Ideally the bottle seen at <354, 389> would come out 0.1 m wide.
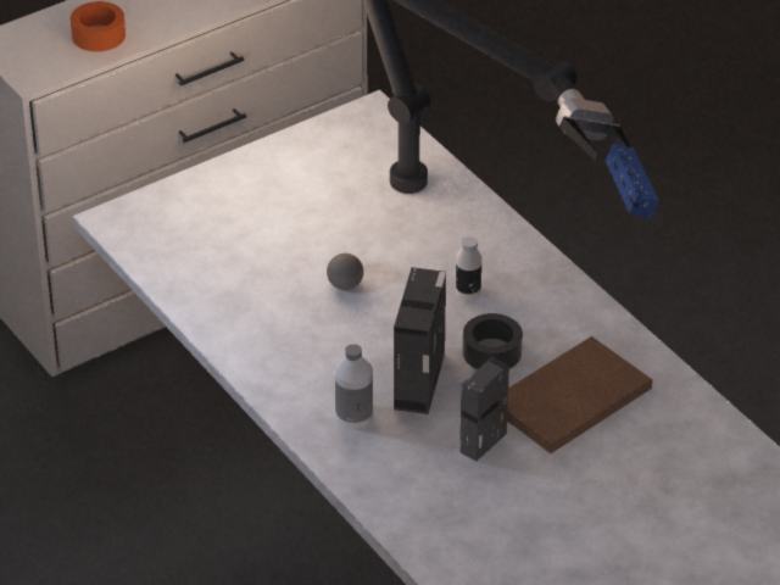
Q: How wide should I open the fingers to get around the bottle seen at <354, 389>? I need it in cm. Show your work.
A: Distance: about 505.5 cm
Edge pixels: (335, 386), (372, 386)
Span in the image = 372 - 335 = 37 px
Focal length: about 2830 px
Physical span = distance * span in the image / focal length = 505.5 * 37 / 2830 = 6.6 cm
